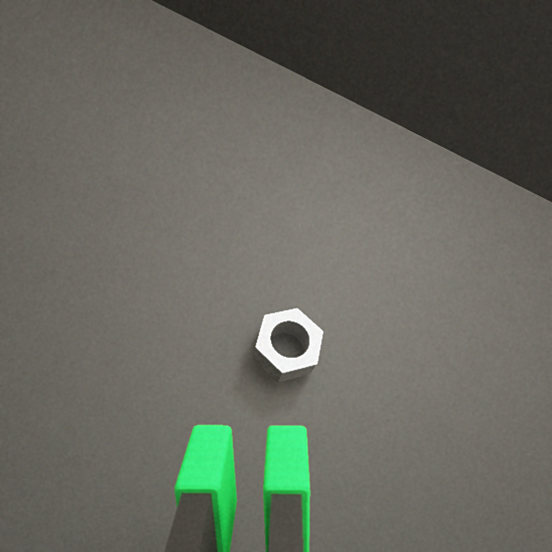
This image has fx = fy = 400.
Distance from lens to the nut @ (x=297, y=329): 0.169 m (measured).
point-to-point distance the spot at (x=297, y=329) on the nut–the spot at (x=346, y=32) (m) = 0.529
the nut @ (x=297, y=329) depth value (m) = 0.169
